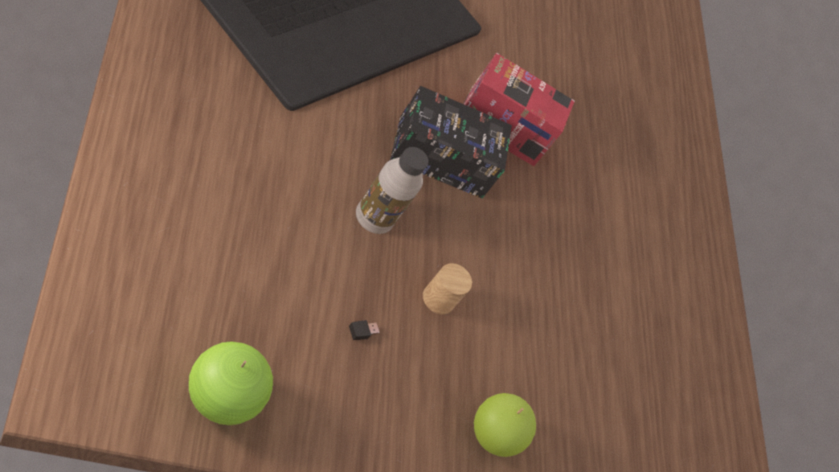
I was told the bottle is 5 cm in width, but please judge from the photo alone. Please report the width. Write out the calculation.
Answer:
Distance ≈ 135.5 cm
Edges: (376, 177), (410, 201)
Size in the image = √((410 − 376)² + (201 − 177)²) = 42 px
Focal length ≈ 1210 px
True size = distance × size in the image ÷ focal length = 135.5 × 42 ÷ 1210 = 4.7 cm
